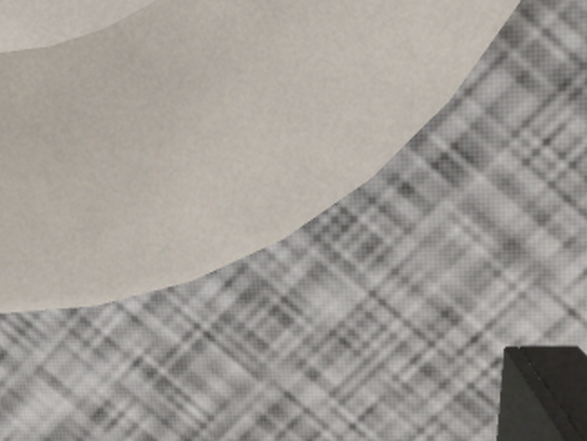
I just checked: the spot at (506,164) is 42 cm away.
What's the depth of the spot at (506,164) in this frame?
42 cm.
